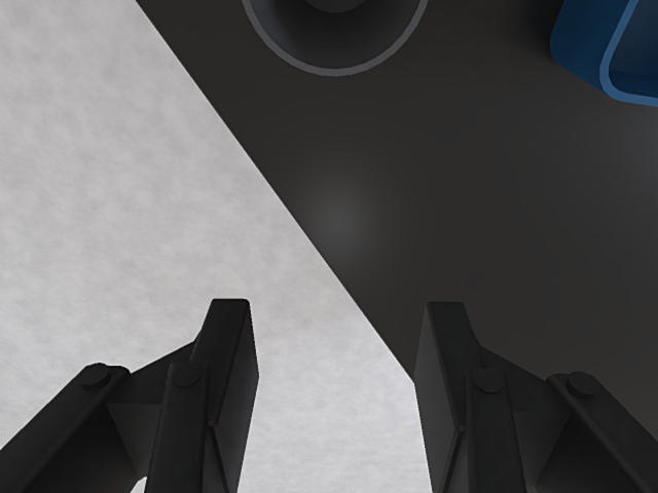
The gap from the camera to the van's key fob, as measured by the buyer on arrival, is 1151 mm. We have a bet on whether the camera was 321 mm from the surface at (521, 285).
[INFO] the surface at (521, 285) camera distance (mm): 366
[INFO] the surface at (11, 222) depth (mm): 1351
